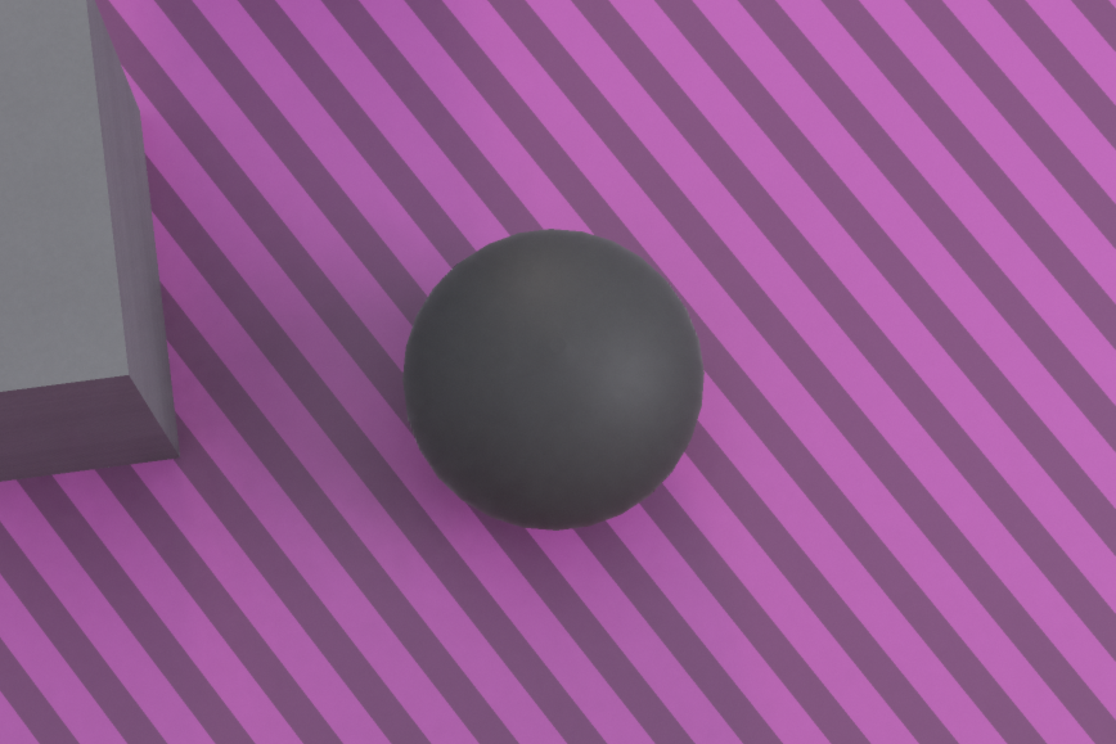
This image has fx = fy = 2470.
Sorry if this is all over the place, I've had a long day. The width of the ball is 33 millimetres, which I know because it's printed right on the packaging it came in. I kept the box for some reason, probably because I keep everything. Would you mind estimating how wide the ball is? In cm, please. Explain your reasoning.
Actual span = 3.3 cm (as stated)
Answer: 3.3 cm
